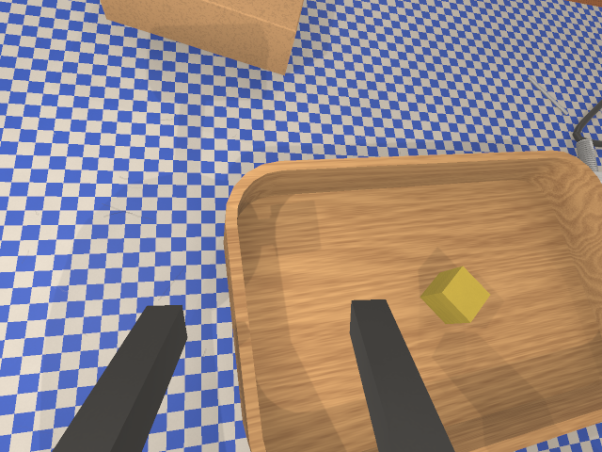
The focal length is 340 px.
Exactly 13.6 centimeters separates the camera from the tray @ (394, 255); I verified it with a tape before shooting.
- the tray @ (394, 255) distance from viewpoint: 13.6 centimeters
